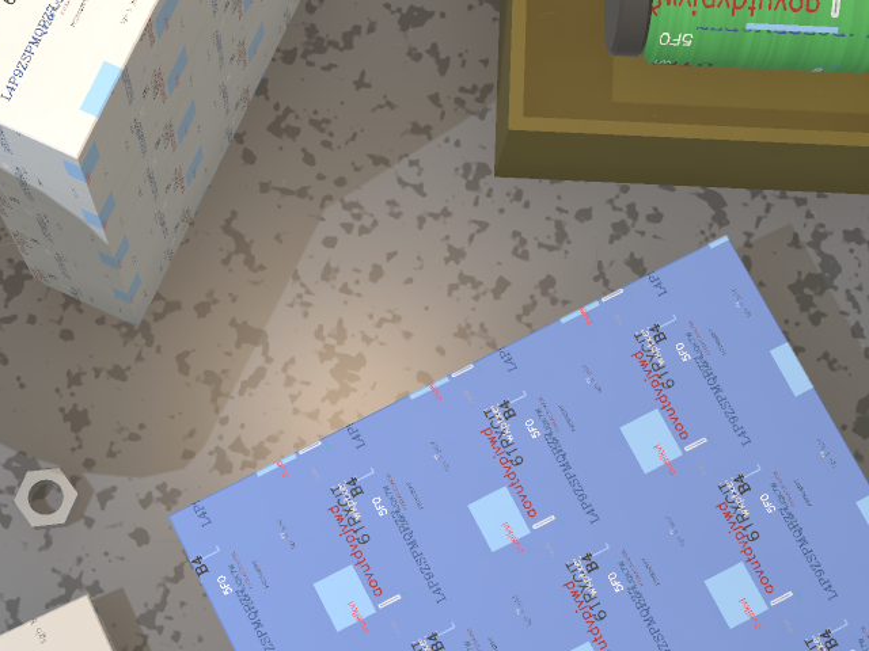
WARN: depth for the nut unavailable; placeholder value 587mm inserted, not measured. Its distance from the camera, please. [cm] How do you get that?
Real size: about 2.5 cm
Edge pixels: (25, 515), (69, 483)
Size in the image = sqrt((69 - 25)^2 + (515 - 483)^2) = 54 px
Focal length: about 2140 px
Distance = focal length * real size / size in the image = 2140 * 2.5 / 54 = 99.1 cm
